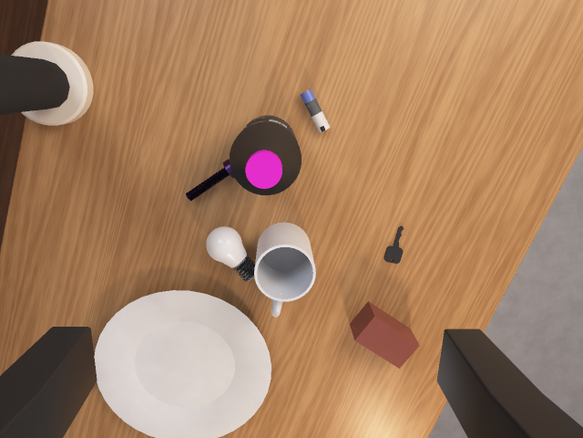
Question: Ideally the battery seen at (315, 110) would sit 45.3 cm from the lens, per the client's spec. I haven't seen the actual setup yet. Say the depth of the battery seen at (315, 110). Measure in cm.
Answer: 51.2 cm

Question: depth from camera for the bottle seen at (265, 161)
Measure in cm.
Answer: 35.7 cm

